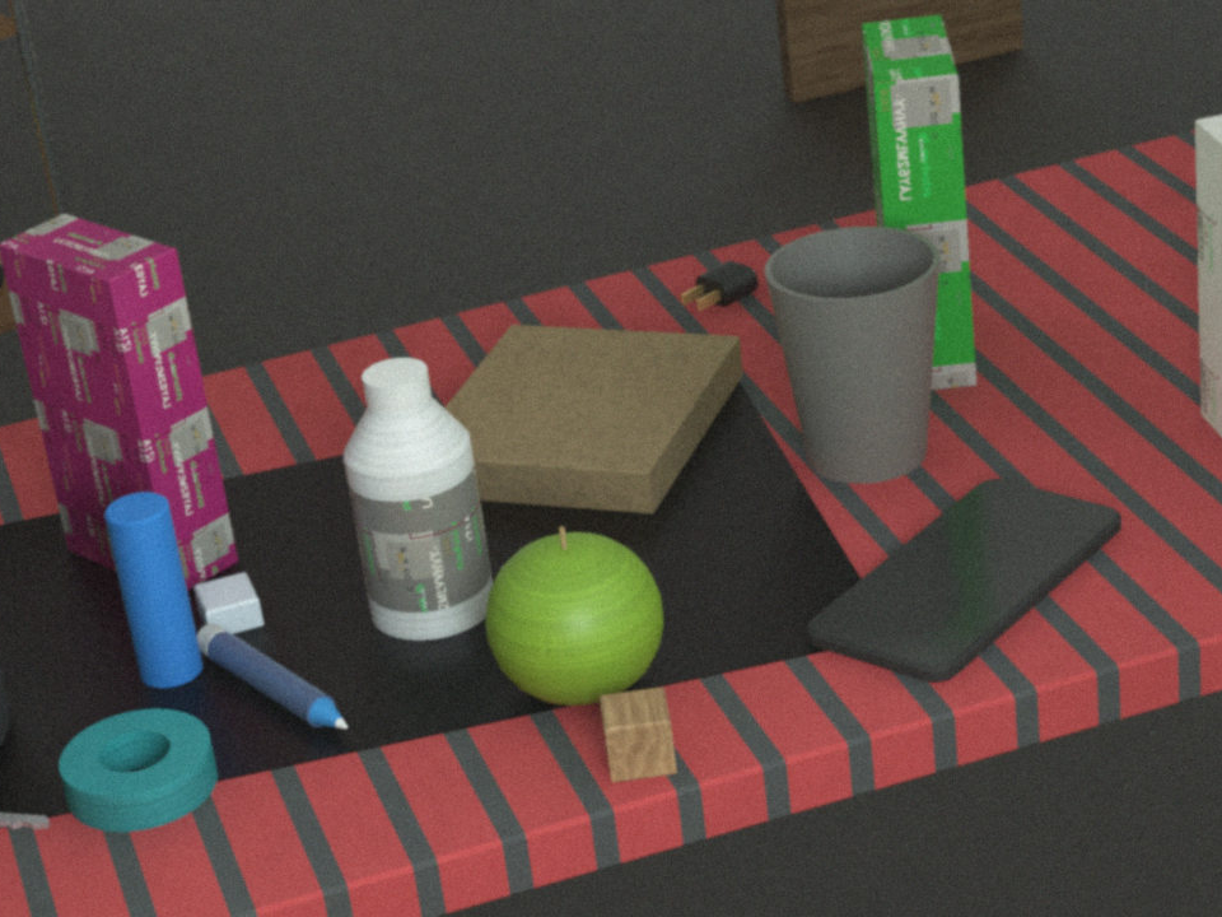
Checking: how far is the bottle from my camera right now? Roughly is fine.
about 133 cm
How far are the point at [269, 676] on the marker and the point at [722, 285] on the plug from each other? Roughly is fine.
about 43 cm
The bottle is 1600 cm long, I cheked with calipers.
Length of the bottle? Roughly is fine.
I think there's been a mix-up: it looks like 13 cm, not 1600 cm.
